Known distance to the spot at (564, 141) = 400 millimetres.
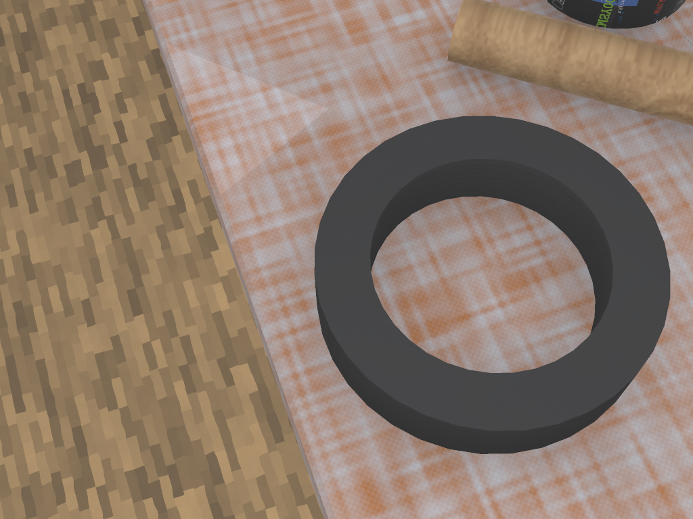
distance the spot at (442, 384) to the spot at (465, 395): 10 millimetres
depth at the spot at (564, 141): 400 millimetres
